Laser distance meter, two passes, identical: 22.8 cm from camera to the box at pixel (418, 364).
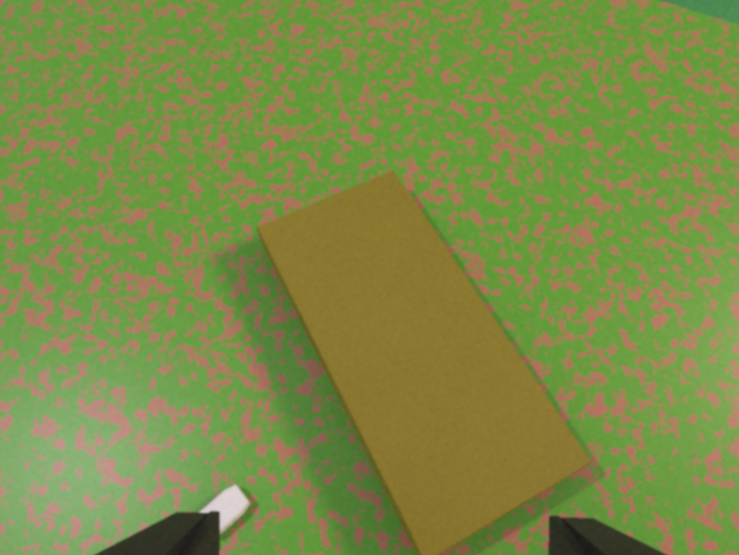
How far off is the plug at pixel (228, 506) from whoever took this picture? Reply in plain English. Depth: 21.3 cm.
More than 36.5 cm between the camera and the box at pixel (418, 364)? Nope.
